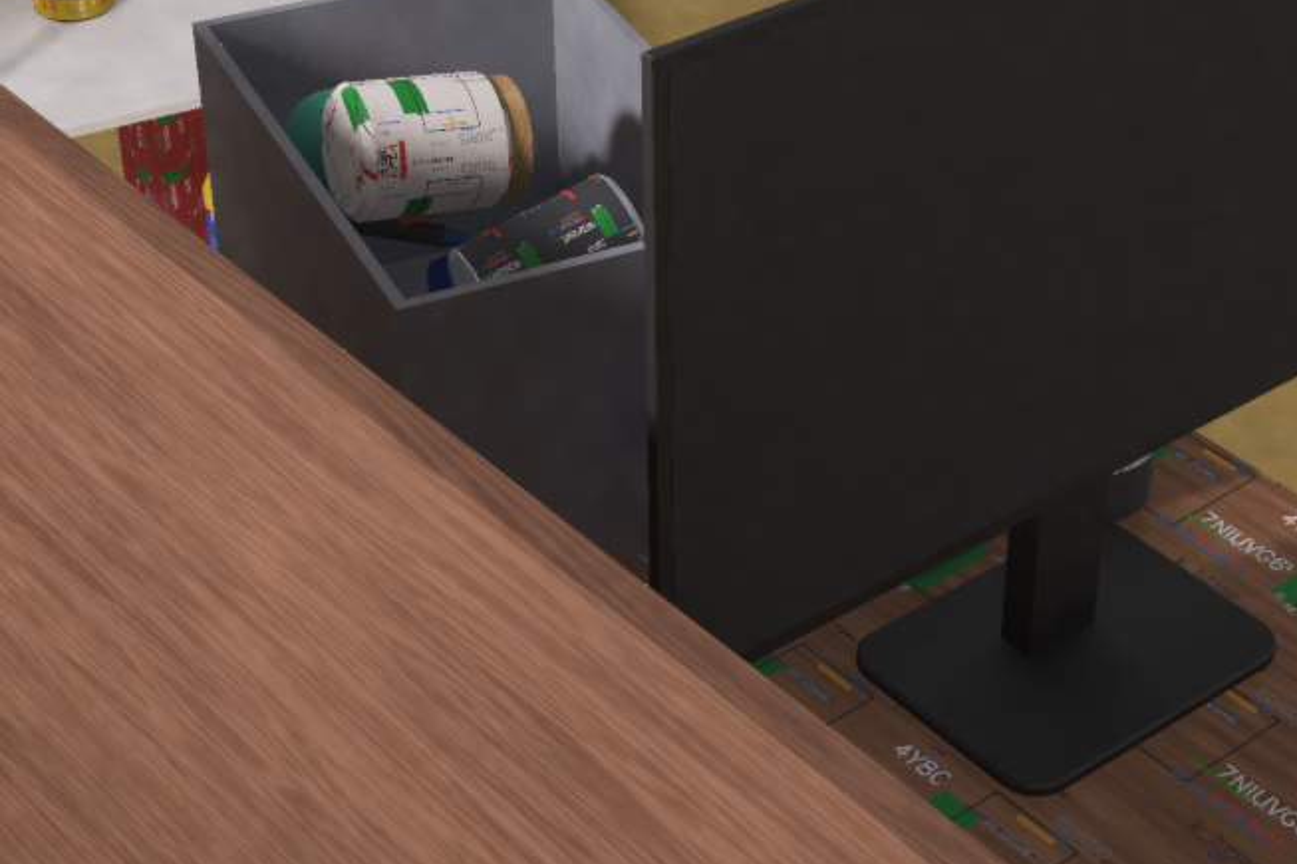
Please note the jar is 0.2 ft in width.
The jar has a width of 0.2 ft.
